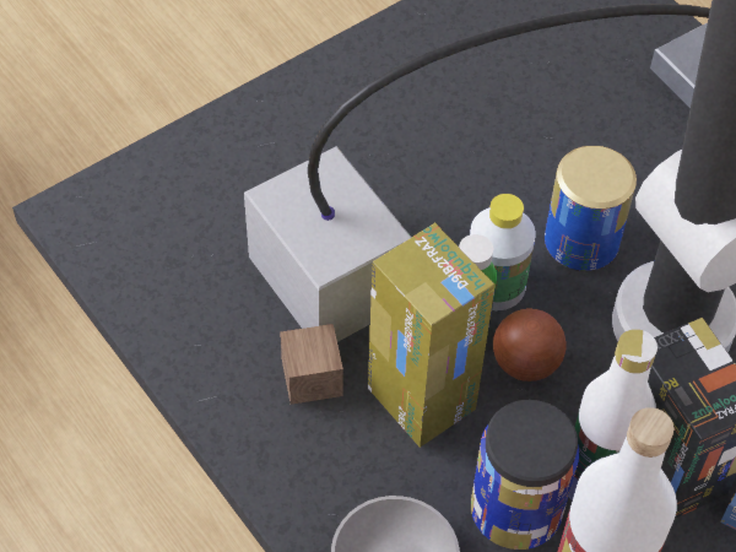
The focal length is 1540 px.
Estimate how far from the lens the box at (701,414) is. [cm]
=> About 124.1 cm
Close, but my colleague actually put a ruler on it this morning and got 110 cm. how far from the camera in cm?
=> 110 cm
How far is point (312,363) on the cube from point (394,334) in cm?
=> About 10.3 cm
